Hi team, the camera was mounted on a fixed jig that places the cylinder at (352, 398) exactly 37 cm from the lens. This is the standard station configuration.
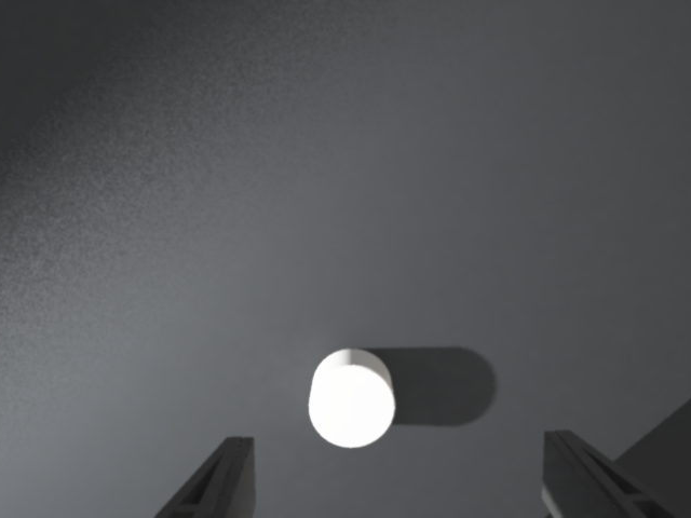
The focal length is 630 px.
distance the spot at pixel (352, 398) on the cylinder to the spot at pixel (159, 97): 21.3 cm.
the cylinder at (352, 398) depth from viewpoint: 37 cm.
